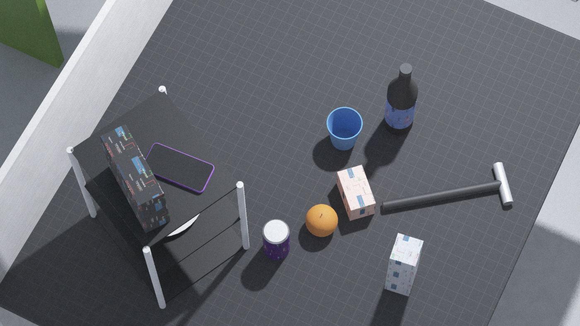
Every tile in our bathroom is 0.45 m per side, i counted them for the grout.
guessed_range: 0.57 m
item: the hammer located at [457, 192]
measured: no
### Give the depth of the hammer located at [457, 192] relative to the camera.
It's about 3.53 m away.

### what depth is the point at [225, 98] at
The camera is 3.67 m from the point at [225, 98].

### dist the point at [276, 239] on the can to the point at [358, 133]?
Approximately 0.36 m.

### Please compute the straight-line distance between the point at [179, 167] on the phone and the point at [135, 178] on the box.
Looks like 0.19 m.

